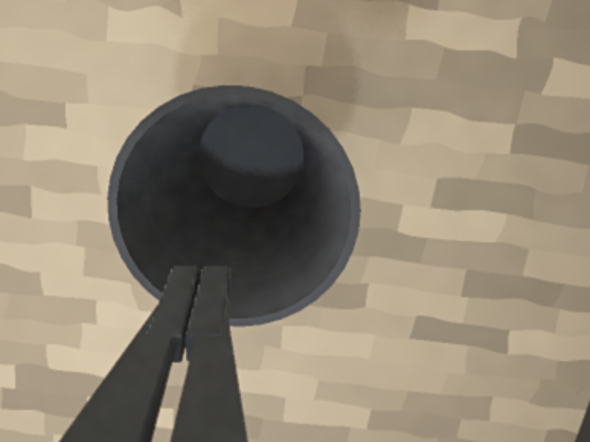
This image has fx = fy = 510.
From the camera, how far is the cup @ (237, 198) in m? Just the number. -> 0.244
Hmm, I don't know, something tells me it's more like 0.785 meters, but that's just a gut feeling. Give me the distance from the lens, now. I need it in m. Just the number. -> 0.244
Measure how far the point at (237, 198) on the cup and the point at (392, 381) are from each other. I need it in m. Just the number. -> 0.132
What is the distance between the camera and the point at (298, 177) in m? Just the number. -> 0.242
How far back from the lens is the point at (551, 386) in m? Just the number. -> 0.286
